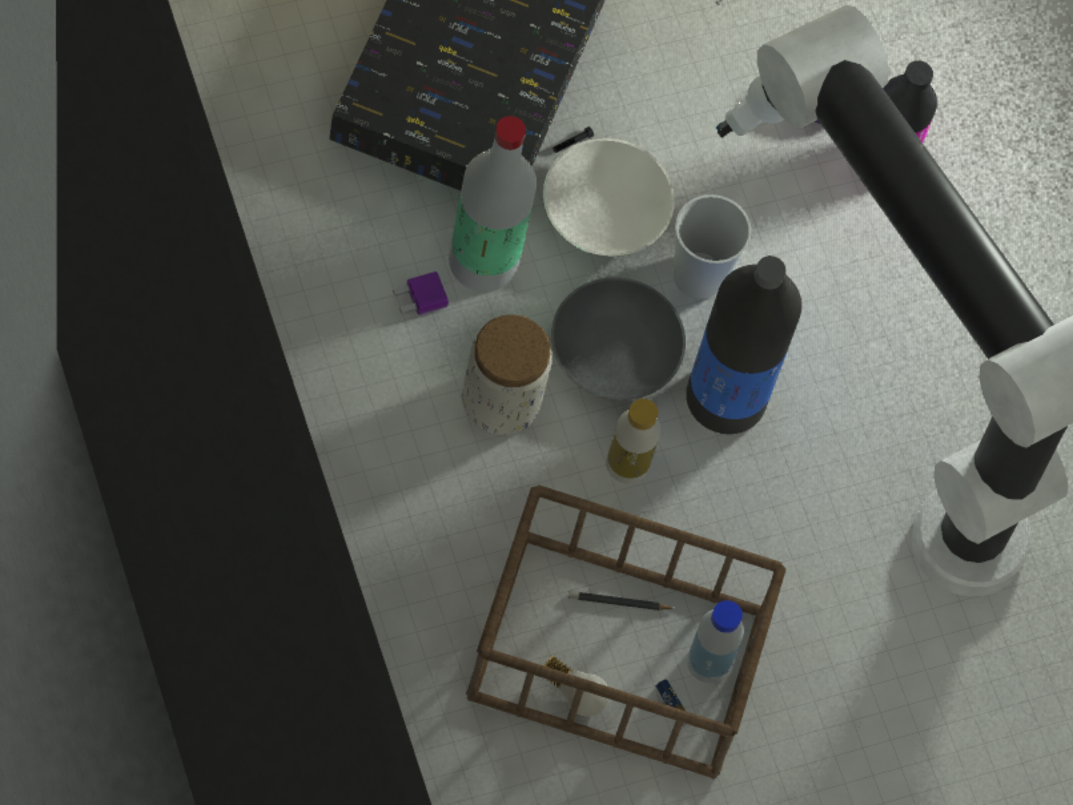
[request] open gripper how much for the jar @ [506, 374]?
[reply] around 0.08 m
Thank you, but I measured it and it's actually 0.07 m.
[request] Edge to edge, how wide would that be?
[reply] 0.07 m
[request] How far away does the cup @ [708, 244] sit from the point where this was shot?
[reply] around 3.81 m
